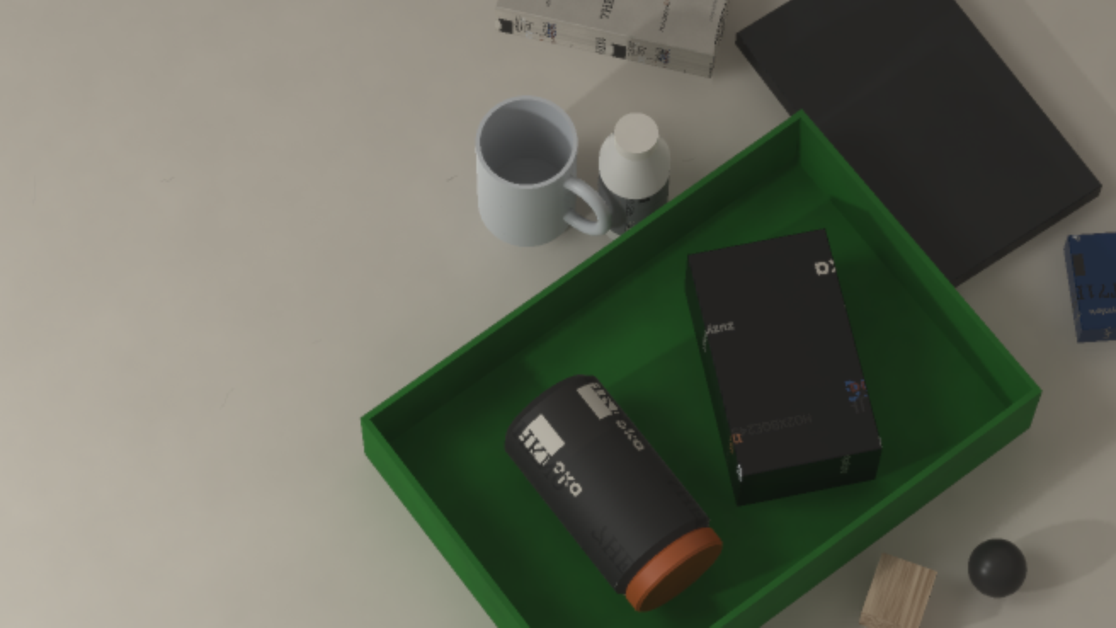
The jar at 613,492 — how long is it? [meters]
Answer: 0.16
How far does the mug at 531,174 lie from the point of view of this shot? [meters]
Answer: 2.74
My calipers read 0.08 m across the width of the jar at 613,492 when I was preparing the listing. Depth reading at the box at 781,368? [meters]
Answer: 2.69
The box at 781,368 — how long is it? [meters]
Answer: 0.18
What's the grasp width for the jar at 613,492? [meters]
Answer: 0.08
